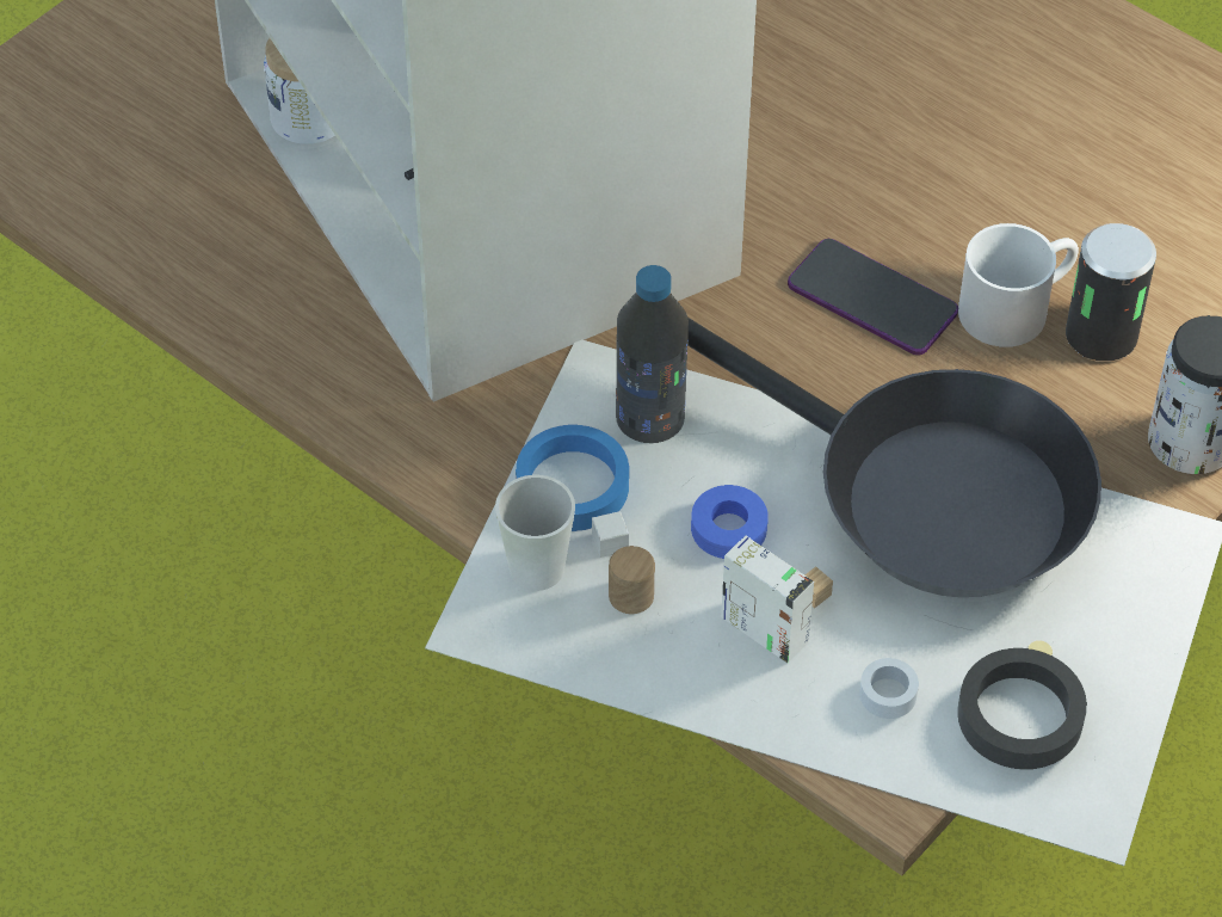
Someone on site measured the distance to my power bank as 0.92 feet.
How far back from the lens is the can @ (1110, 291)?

approx. 8.7 feet

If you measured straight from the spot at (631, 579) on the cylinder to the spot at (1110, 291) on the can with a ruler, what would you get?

approx. 1.7 feet

